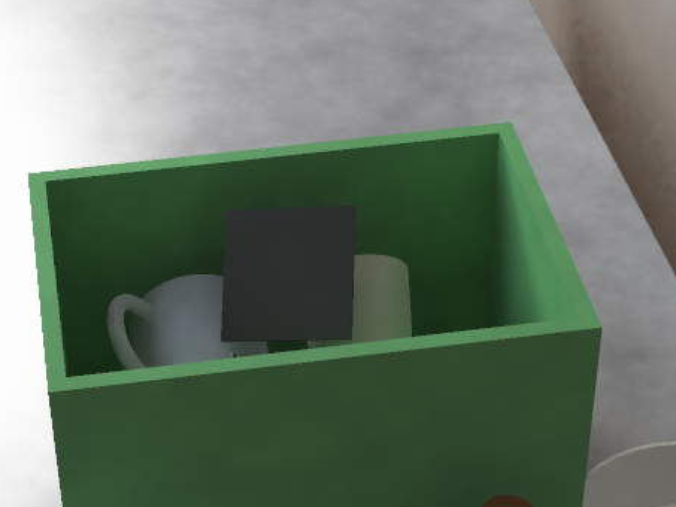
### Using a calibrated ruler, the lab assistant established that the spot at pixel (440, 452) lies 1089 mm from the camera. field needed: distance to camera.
1089 mm

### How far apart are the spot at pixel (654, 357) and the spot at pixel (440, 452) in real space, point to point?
323 mm

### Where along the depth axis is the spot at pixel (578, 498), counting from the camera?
1132 mm

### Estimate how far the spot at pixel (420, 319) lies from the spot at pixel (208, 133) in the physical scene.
370 mm

